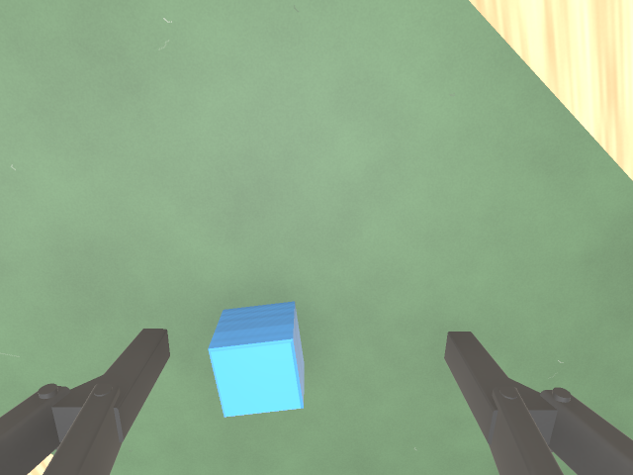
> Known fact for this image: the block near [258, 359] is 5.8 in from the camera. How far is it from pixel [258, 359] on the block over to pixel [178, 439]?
3.4 in.
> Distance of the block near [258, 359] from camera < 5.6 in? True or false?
False.
